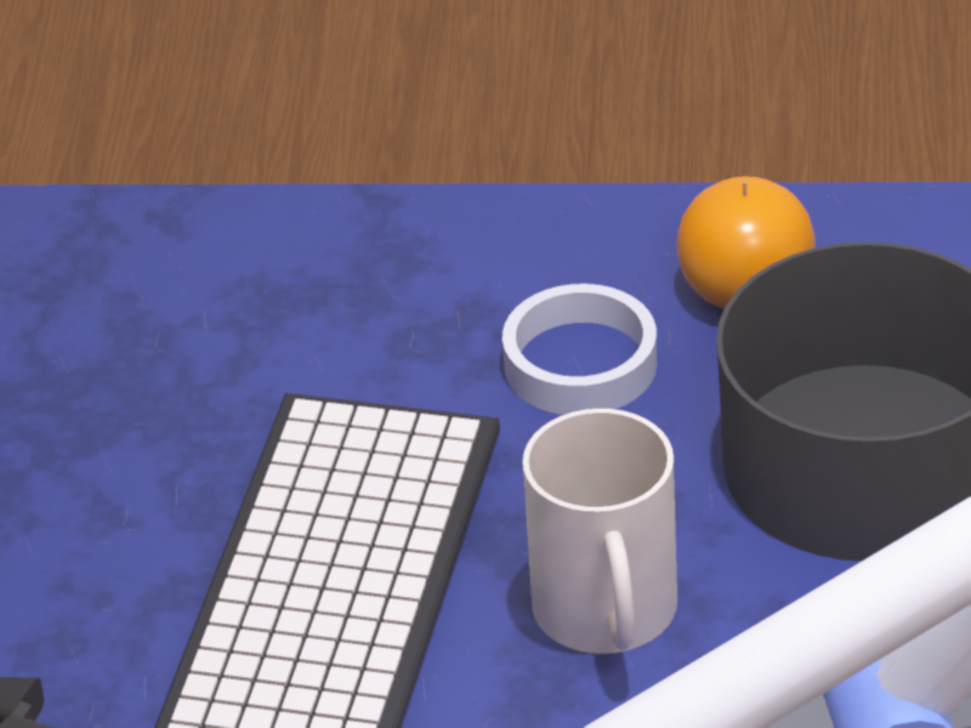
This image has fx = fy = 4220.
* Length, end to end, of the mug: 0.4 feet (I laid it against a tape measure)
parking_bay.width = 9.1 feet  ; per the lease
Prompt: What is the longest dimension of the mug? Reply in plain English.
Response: 0.4 feet, as you mentioned.

